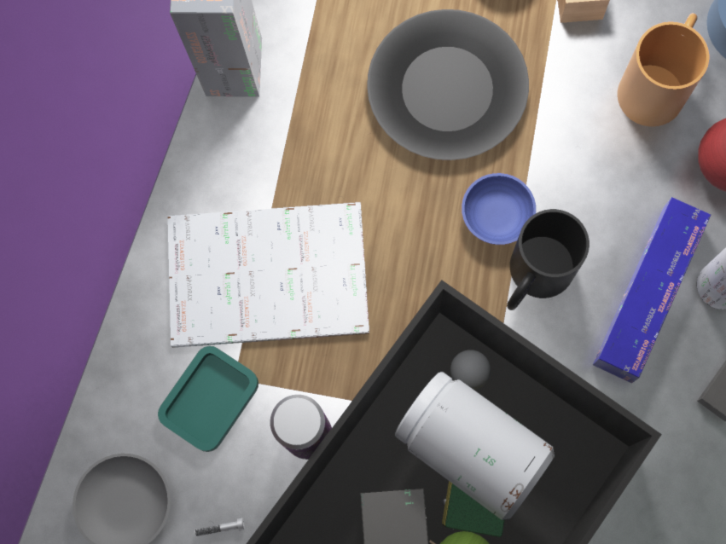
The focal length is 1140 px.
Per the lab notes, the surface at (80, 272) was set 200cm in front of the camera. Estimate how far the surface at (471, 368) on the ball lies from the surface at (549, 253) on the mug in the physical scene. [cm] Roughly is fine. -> I get 17cm.
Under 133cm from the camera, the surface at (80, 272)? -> No.
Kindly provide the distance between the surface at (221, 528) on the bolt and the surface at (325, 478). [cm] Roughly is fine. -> 12cm
